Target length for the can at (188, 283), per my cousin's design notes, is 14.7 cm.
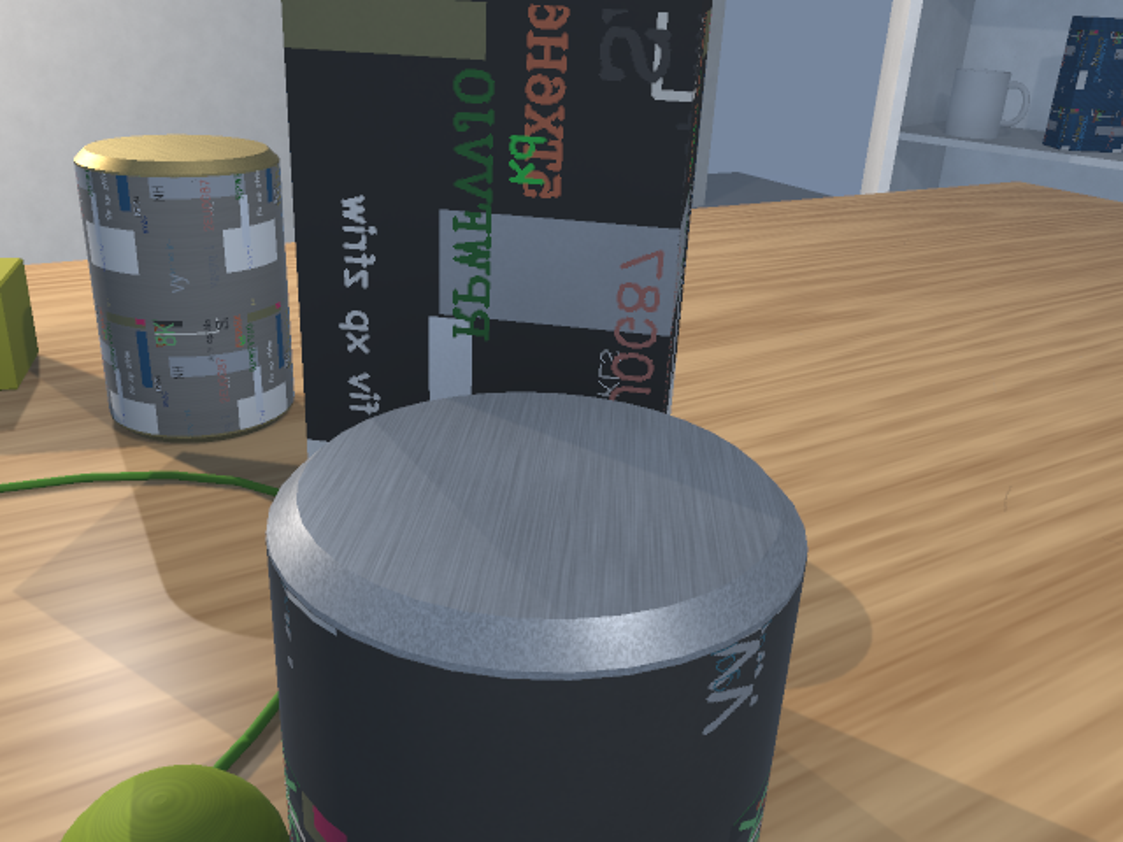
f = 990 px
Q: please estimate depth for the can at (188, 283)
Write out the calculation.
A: Actual size: about 12.2 cm
Endpoints: (175, 135), (195, 443)
Size in pixels = sqrt((195 - 175)^2 + (443 - 135)^2) = 309 px
Depth = focal length * actual size / size in pixels = 990 * 12.2 / 309 = 39.1 cm
